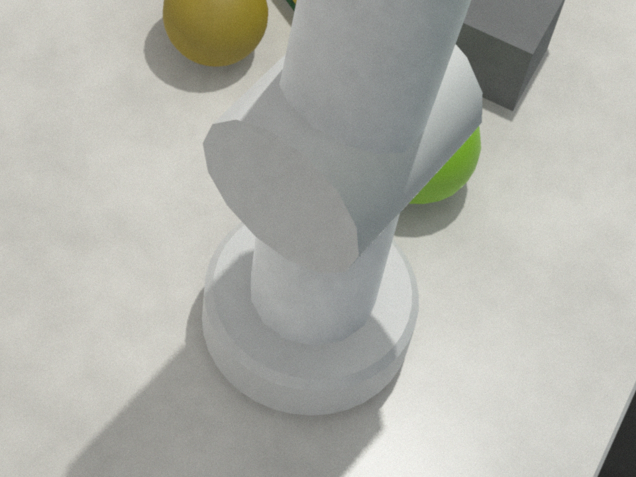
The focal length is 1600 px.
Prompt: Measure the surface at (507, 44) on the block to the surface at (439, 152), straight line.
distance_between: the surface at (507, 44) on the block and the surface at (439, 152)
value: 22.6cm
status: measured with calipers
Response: 22.6cm

